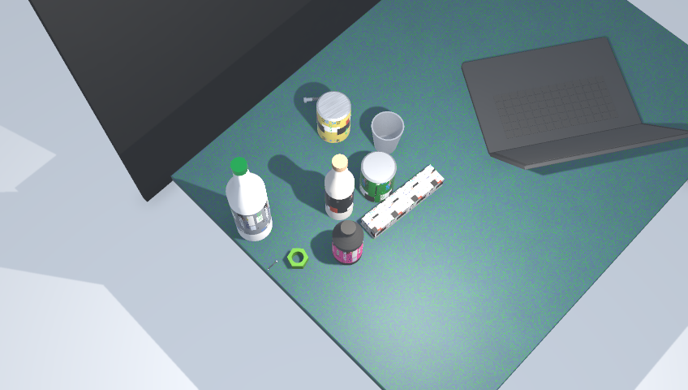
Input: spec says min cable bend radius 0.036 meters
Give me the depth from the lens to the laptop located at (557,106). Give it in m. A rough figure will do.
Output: Approx. 1.8 meters.
